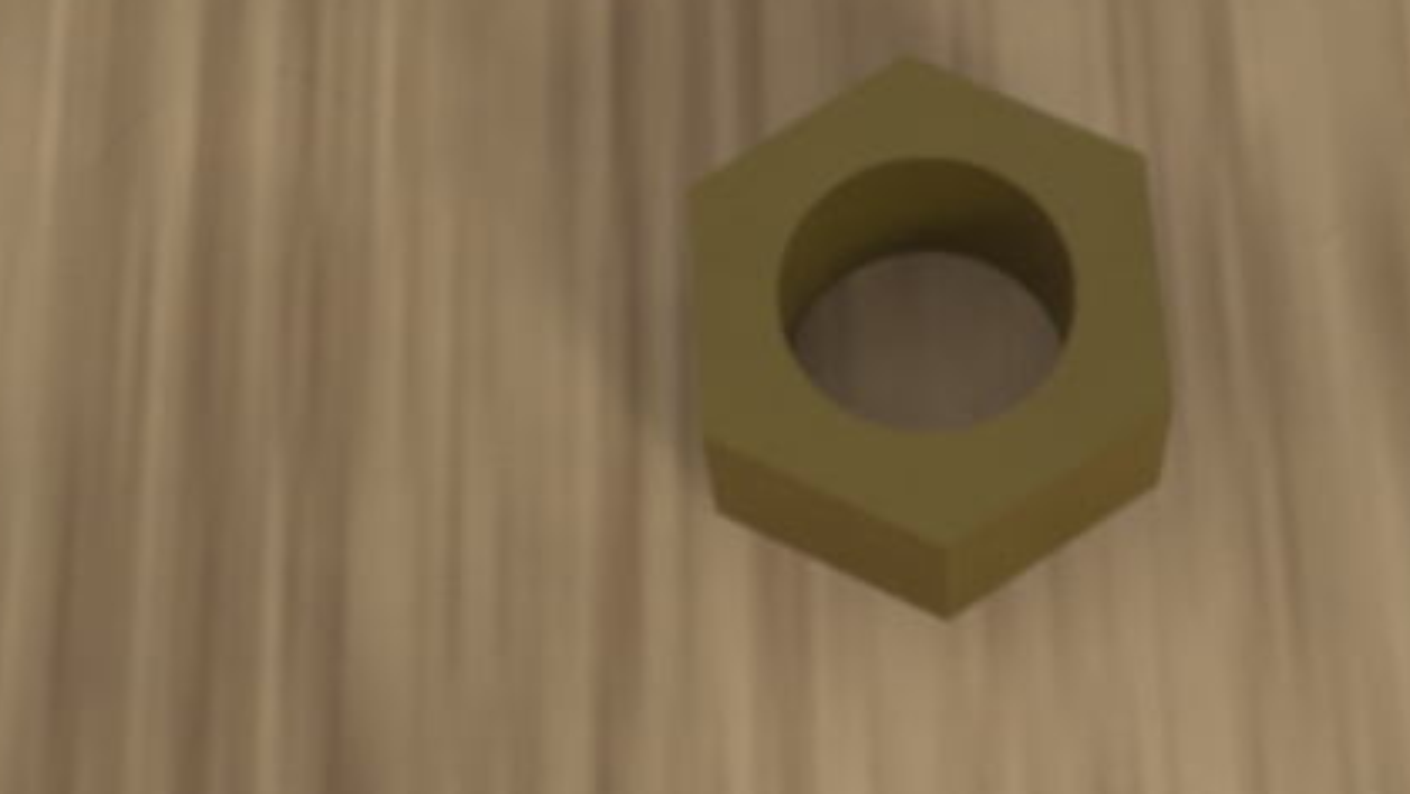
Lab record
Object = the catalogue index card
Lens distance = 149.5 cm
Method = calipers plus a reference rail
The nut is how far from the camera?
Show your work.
True span: about 3.8 cm
Opposite edges: (696, 363), (1161, 311)
Apparent span = sqrt((1161 - 696)^2 + (363 - 311)^2) = 468 px
Focal length: about 3240 px
Depth = focal length * true span / apparent span = 3240 * 3.8 / 468 = 26.3 cm
